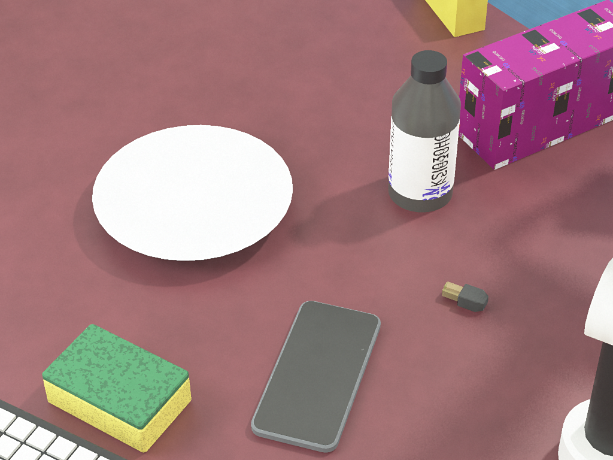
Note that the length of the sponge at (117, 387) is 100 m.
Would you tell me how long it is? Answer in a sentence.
About 103 millimeters, going by the photo. Is 100 m a typo?
